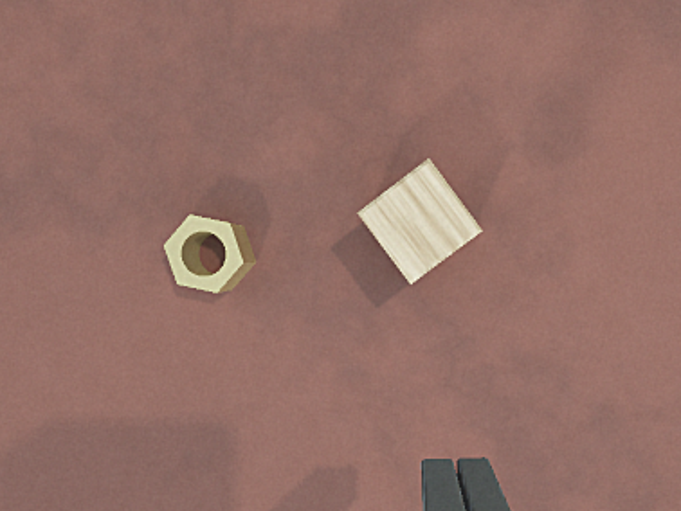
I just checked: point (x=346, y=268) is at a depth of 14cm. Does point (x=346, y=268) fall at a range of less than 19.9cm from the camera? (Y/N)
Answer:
Y
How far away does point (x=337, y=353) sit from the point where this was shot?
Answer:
14cm
